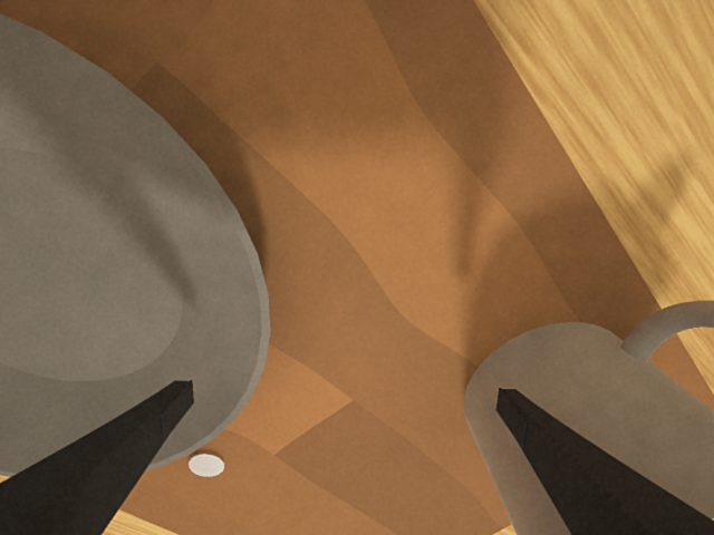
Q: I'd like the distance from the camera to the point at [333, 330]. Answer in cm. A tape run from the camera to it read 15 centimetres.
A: 15
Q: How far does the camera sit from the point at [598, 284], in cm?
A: 15
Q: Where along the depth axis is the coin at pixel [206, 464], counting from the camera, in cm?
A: 17.7
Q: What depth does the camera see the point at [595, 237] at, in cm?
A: 14
